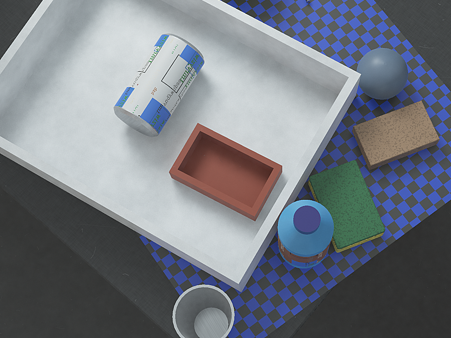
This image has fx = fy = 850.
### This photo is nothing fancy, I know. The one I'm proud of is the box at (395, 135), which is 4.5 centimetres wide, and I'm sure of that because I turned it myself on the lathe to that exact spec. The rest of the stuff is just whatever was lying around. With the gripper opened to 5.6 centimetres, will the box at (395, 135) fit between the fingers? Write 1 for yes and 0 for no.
1

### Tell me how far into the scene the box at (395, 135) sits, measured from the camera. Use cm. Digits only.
79.5

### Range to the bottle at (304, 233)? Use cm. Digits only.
68.5

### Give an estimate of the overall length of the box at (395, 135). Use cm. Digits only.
7.3

